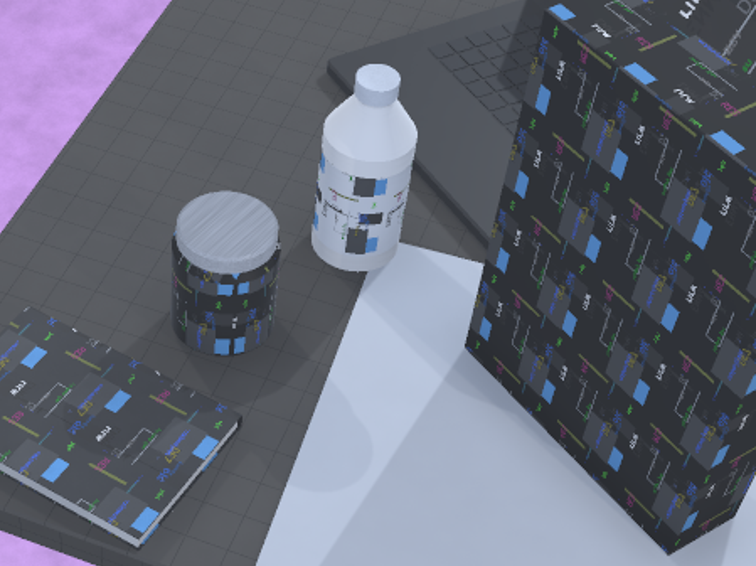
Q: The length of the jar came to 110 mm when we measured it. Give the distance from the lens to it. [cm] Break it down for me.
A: Real size ≈ 11.0 cm (your figure)
Endpoints: (222, 356), (228, 193)
Size in the image = sqrt((228 - 222)^2 + (356 - 193)^2) = 163 px
Focal length ≈ 1500 px
Distance from the camera = focal length * real size / size in the image = 1500 * 11.0 / 163 = 101.2 cm
